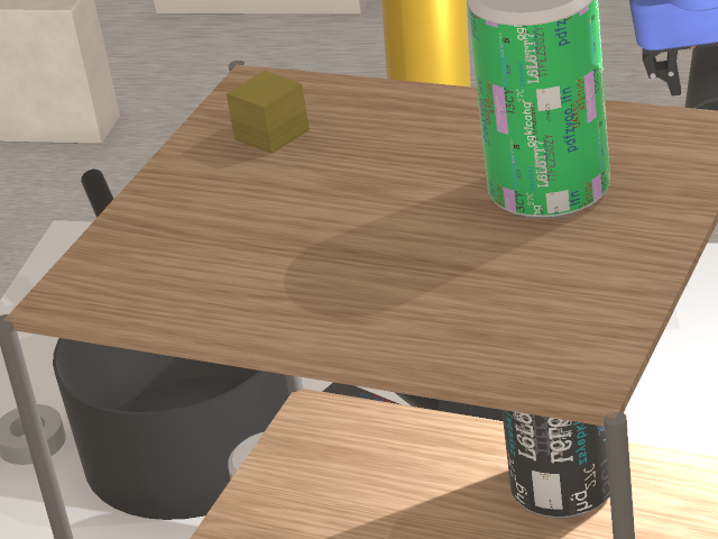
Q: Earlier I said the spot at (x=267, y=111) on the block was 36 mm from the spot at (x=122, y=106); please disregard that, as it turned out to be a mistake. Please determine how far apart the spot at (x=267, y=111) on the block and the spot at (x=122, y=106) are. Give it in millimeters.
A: 3003 mm
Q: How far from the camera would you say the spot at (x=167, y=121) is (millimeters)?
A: 4043 mm
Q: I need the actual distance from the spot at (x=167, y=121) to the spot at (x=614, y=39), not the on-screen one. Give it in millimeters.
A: 906 mm
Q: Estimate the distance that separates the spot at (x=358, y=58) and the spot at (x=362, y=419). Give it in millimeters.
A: 2839 mm
